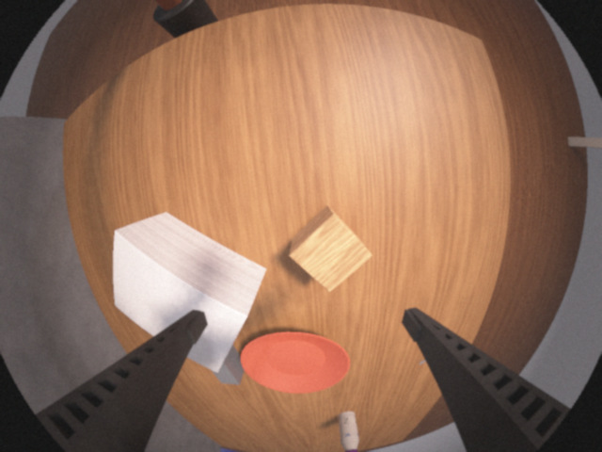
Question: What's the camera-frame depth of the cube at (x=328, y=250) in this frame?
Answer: About 7.3 in.

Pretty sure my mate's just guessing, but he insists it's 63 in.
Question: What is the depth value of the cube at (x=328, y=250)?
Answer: The cube at (x=328, y=250) sits about 7.3 in away.

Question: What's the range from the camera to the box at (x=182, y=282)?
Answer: Around 6.1 in.

